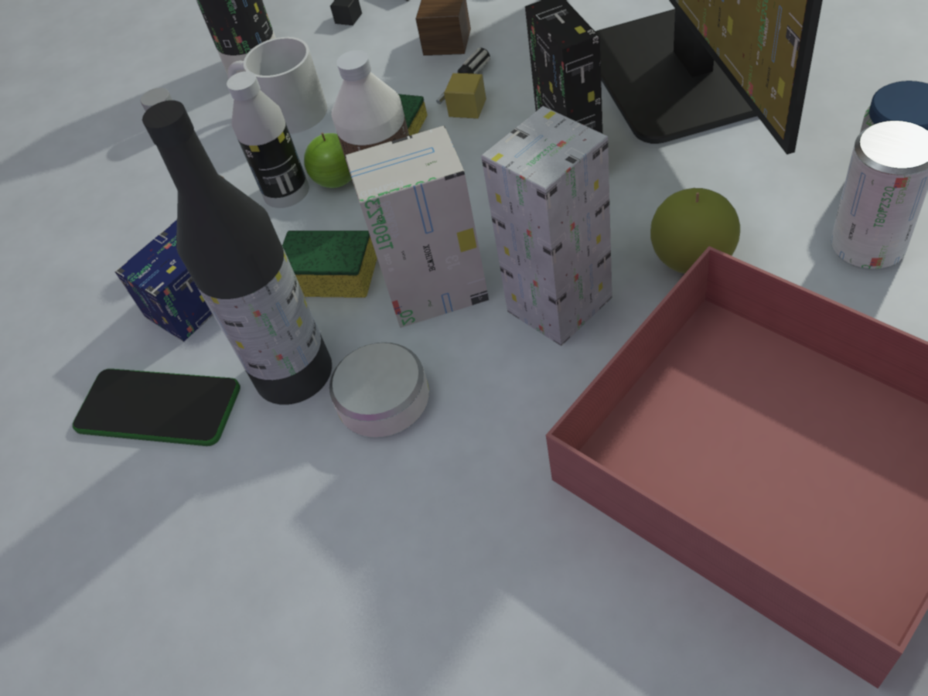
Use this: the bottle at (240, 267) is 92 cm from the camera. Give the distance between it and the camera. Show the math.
Depth = 92.0 cm, as given
So the depth is 92.0 cm.
